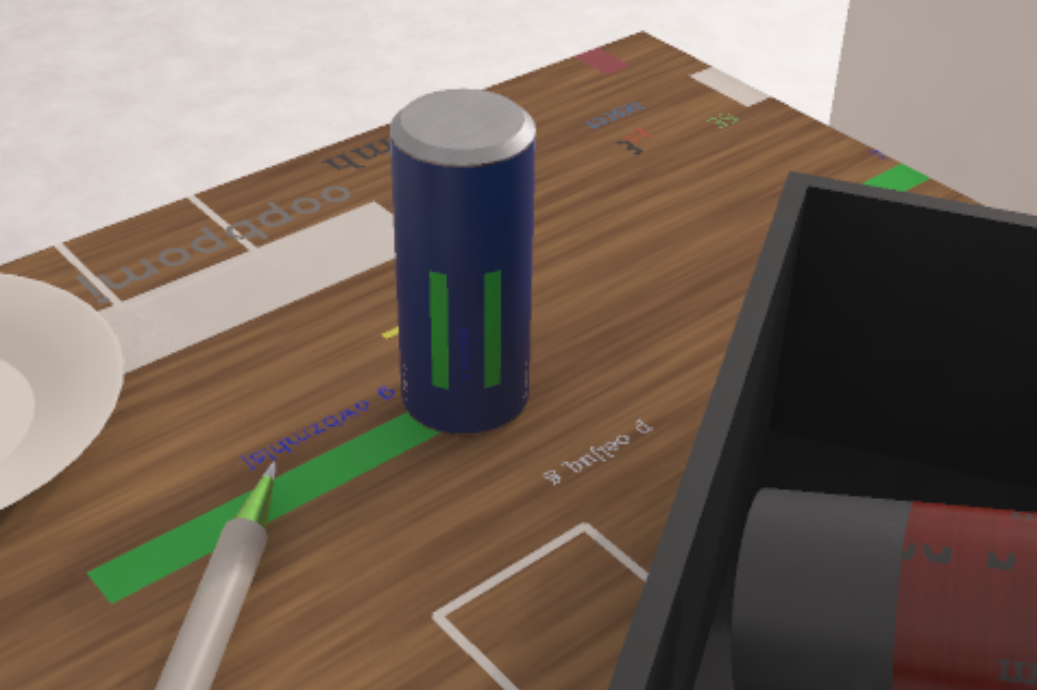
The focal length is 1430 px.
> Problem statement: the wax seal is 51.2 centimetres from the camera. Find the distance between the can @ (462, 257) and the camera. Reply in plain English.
Maybe 52.3 centimetres.
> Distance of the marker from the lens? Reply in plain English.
47.3 centimetres.
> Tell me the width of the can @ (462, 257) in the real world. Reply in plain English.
Close to 5.1 centimetres.
